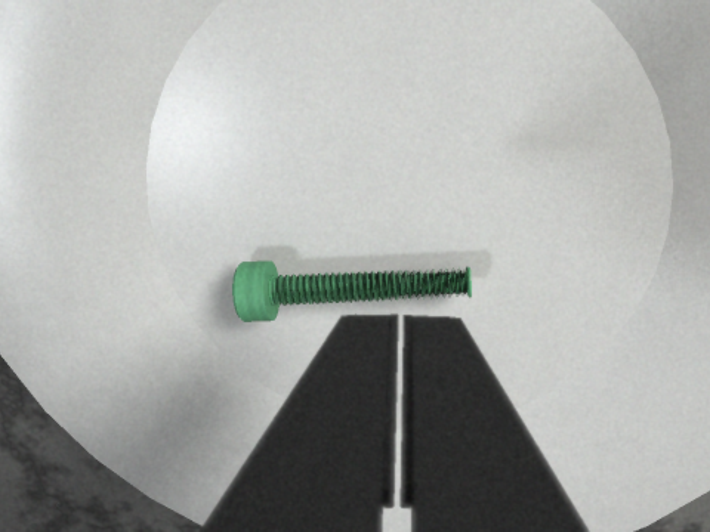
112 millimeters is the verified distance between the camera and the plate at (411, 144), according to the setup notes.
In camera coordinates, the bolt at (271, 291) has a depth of 118 millimeters.
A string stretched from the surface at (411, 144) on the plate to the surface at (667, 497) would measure 89 millimeters.
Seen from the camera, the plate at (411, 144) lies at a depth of 112 millimeters.
